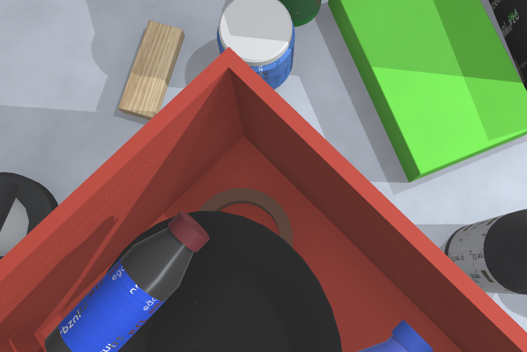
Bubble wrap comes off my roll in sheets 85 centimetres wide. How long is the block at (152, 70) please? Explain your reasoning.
Depth ≈ 65.4 cm
Opposite edges: (136, 116), (167, 25)
Size in pixels = √((167 - 136)² + (116 - 25)²) = 96 px
Focal length ≈ 630 px
Physical size = depth · size in pixels / focal length = 65.4 · 96 / 630 = 10.0 cm
